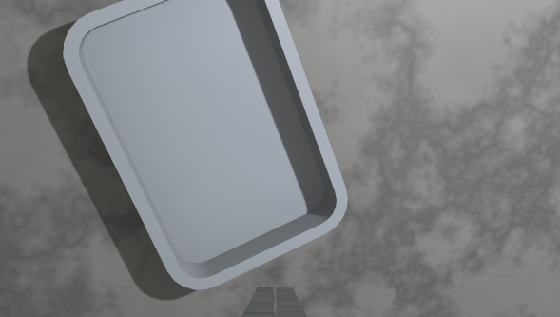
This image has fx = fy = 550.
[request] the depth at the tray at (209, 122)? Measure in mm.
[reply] 357 millimetres.
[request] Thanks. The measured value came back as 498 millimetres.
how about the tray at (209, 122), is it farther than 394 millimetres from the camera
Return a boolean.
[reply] True
